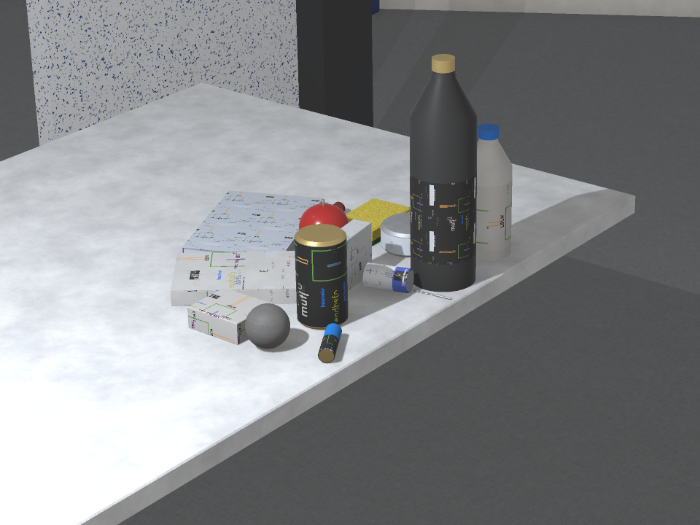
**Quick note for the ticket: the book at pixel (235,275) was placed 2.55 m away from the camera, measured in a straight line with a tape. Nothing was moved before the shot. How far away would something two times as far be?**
That would be 5.1 m.

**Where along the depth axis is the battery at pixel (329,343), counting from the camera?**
2.37 m.

